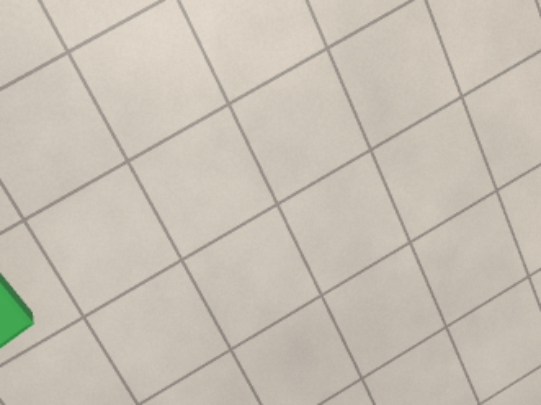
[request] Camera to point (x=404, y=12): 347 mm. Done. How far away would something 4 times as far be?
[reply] 1388 mm
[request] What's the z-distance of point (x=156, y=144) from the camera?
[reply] 317 mm
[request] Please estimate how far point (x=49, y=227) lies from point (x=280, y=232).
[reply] 104 mm
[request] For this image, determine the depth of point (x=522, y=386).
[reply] 403 mm
